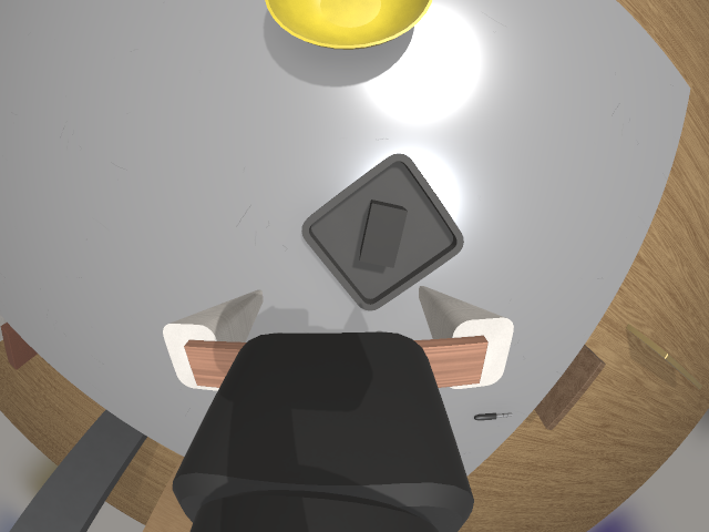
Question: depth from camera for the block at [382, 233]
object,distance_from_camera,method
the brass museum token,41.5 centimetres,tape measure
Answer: 30.3 centimetres

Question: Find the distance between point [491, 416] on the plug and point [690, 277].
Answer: 213.4 centimetres

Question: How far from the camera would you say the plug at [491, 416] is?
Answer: 41.7 centimetres

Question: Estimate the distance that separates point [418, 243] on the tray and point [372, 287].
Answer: 7.3 centimetres

